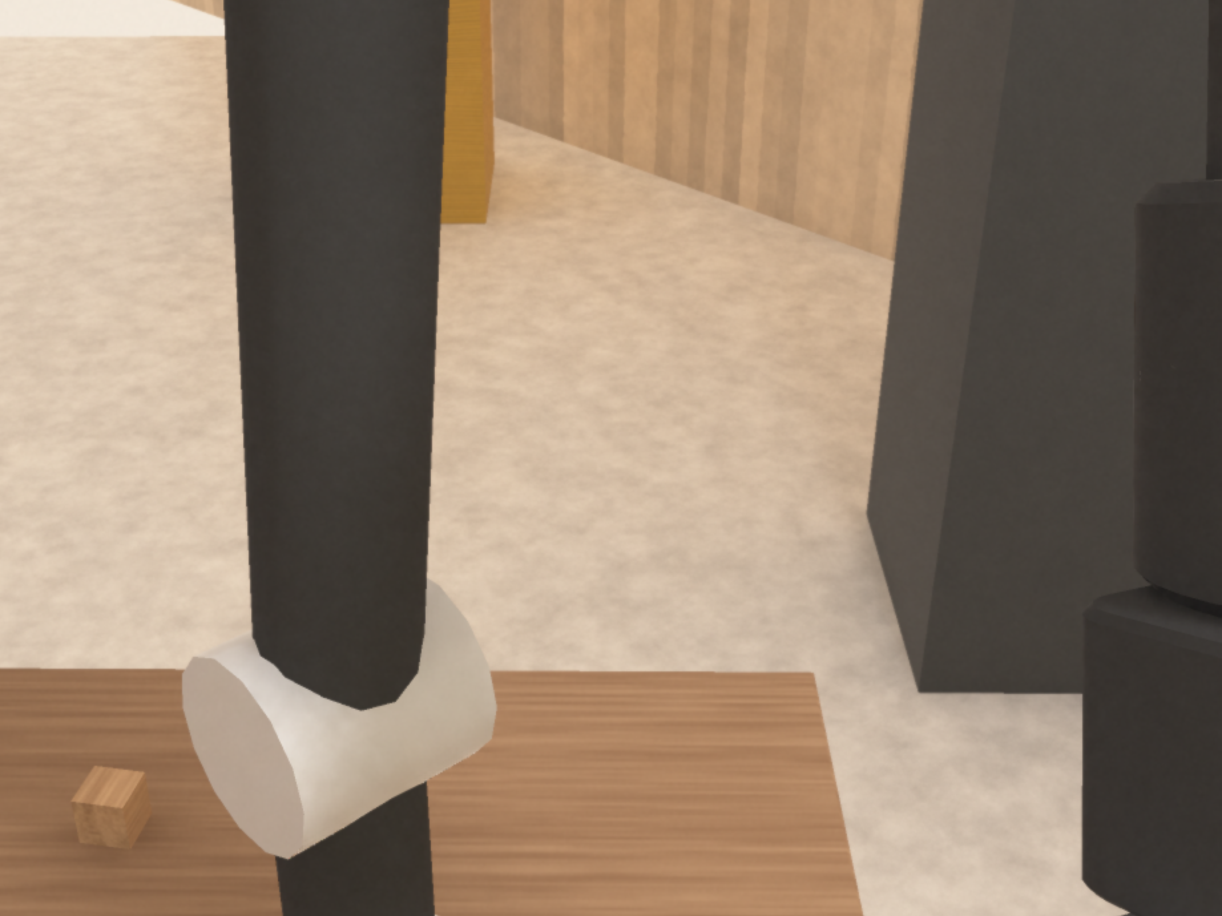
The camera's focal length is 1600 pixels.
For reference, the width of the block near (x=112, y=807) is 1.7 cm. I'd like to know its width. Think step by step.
True size ≈ 1.7 cm (your figure)
There's nothing to calculate: the width is 1.7 cm.
